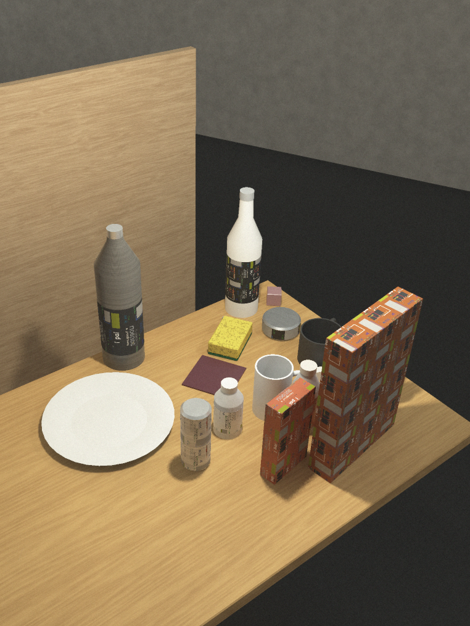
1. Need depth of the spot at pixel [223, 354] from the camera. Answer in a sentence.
I'd estimate 1.52 metres.
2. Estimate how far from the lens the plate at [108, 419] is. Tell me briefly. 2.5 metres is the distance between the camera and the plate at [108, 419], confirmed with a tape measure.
2.5 metres.
